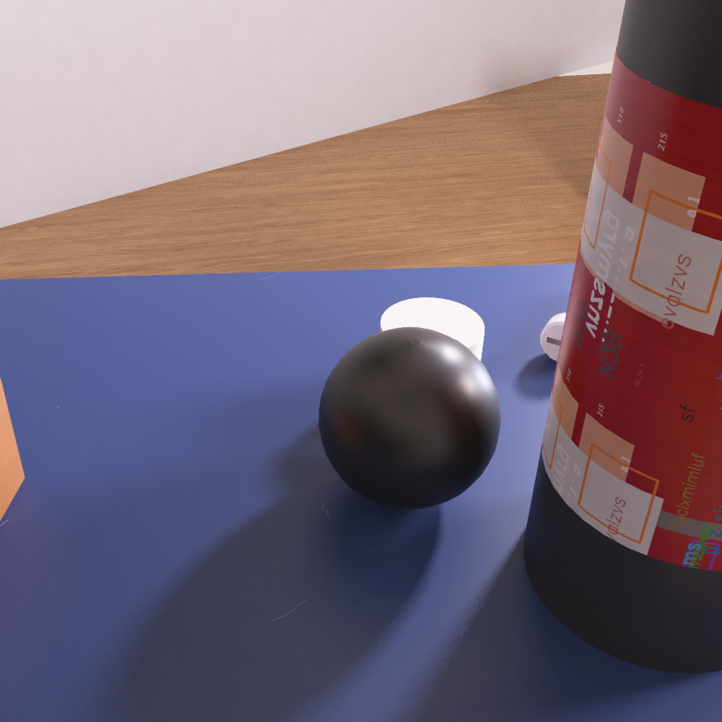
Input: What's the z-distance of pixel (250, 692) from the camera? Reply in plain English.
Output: The depth of pixel (250, 692) is 9.2 inches.
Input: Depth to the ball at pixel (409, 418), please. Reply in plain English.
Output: The scene depth at the ball at pixel (409, 418) is 10 inches.
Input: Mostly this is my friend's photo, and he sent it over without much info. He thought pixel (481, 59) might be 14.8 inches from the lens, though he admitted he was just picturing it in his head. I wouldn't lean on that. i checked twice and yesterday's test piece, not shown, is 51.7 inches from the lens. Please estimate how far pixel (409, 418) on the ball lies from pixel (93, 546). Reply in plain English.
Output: Measured point to point, pixel (409, 418) on the ball and pixel (93, 546) are 4.1 inches apart.
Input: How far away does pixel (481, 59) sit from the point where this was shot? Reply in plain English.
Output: Pixel (481, 59) has a depth from the camera of 189.2 inches.
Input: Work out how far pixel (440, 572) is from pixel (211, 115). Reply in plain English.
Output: Measured point to point, pixel (440, 572) and pixel (211, 115) are 151.2 inches apart.
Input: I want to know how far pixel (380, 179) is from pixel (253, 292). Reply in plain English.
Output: The vector from pixel (380, 179) to pixel (253, 292) has a length of 144.6 inches.
